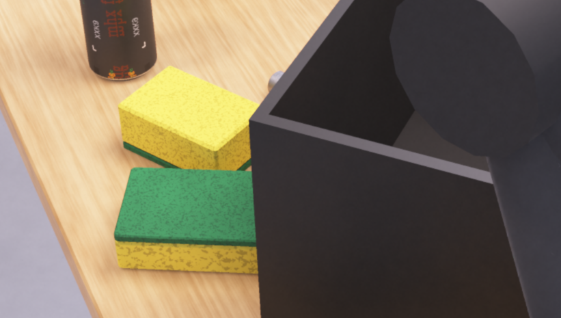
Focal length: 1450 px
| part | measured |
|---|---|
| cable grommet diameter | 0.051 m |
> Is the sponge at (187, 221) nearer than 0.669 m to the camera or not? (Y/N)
N
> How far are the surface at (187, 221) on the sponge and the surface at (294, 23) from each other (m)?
roughly 0.276 m
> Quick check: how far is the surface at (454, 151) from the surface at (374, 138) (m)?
roughly 0.07 m
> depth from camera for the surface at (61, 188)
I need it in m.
roughly 1.014 m
